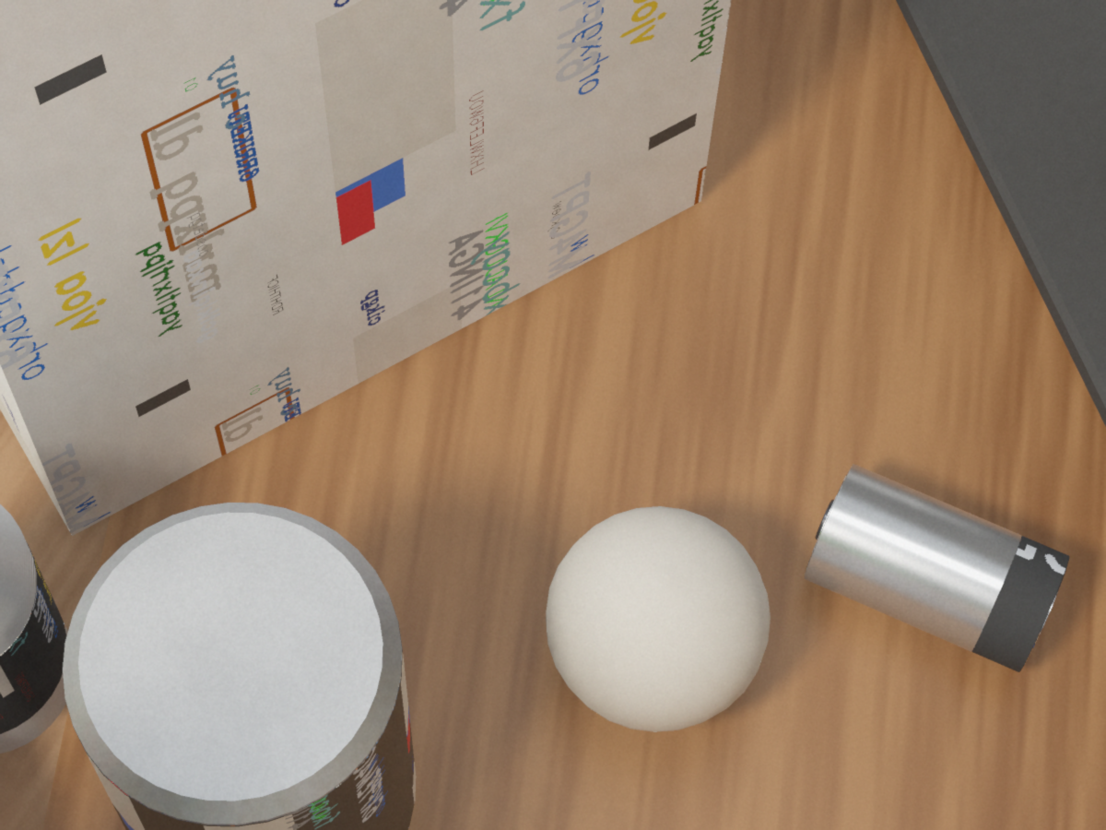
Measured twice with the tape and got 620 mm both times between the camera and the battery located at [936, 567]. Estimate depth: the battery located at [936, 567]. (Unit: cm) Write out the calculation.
Depth ≈ 62.0 cm (given)
There's nothing to calculate: the depth is 62.0 cm.
